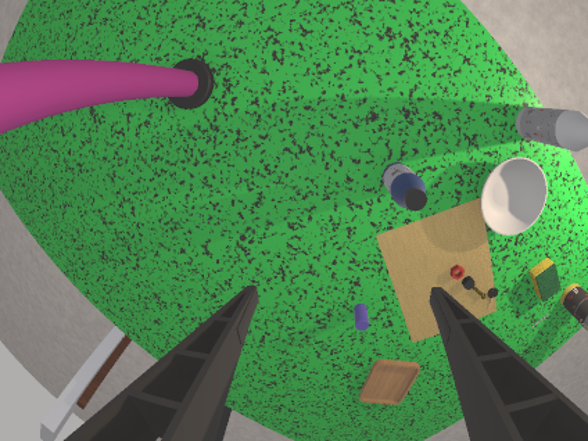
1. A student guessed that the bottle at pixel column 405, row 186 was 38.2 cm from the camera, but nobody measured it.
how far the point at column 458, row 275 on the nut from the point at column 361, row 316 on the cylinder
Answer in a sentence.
From the point at column 458, row 275 on the nut to the point at column 361, row 316 on the cylinder it is 21.4 cm.
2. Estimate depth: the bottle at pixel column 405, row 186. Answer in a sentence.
The depth at the bottle at pixel column 405, row 186 is 39.6 cm.
